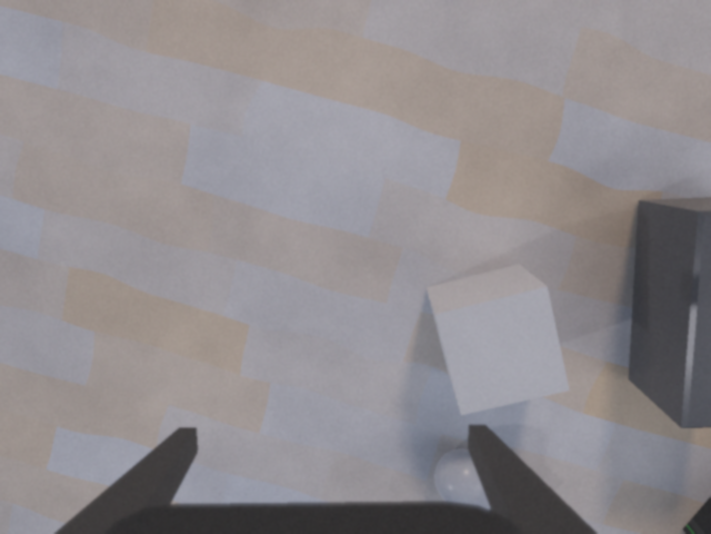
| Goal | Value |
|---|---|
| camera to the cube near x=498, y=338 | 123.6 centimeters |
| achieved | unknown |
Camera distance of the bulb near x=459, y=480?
22.1 centimeters.

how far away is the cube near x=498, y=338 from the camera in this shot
19.1 centimeters.

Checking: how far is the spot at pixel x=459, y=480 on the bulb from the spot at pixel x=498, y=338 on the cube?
6.8 centimeters.

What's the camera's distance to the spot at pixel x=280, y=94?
21.5 centimeters.

